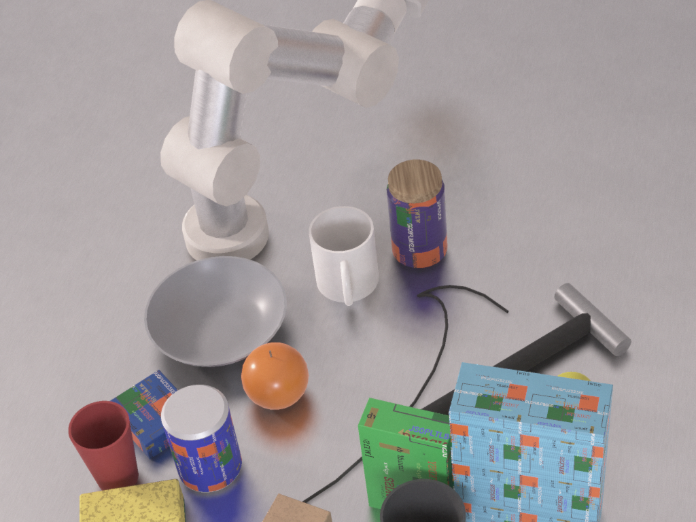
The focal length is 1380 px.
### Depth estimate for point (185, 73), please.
about 2.06 m

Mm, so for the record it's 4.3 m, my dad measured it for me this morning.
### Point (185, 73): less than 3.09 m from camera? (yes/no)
no

